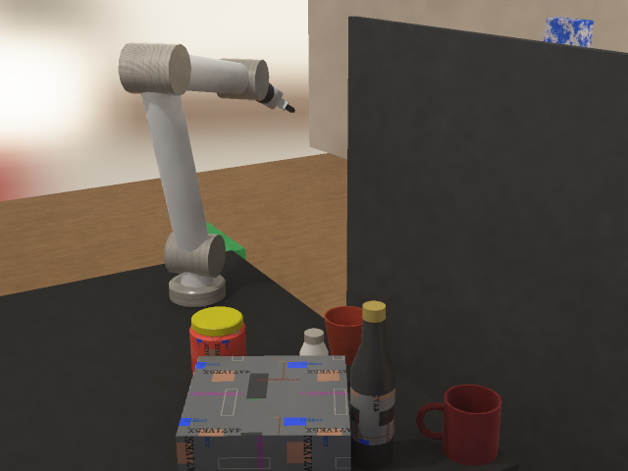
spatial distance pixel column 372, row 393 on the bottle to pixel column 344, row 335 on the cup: 29cm
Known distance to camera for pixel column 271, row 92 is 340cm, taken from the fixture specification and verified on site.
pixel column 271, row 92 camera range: 340cm
